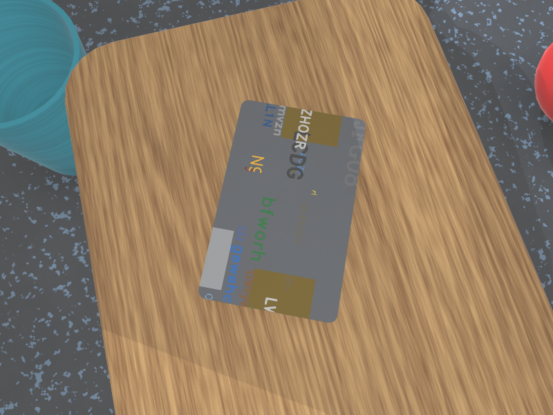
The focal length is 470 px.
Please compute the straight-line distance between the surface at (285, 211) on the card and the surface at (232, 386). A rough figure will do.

roughly 7 cm

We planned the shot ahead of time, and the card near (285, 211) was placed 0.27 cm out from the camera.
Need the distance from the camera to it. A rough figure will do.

I think there's been a mix-up: it looks like 19 cm, not 0.27 cm.

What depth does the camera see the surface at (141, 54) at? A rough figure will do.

roughly 21 cm

